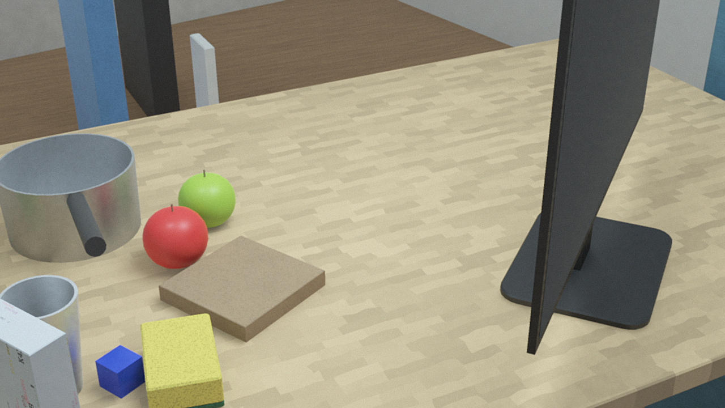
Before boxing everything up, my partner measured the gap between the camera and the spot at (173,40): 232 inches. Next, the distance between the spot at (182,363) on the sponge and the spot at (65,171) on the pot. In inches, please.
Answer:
Roughly 23 inches
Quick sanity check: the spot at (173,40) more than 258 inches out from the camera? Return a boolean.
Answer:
False
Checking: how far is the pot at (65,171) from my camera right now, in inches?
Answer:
Roughly 64 inches
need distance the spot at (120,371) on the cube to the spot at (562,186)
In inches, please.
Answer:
Roughly 23 inches
